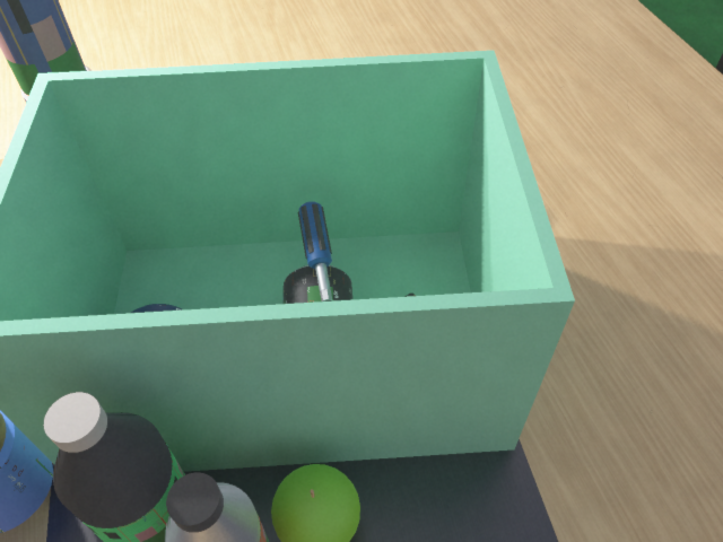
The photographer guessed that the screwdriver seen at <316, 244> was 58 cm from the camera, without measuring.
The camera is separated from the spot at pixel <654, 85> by 88 cm.
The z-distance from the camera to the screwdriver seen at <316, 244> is 59 cm.
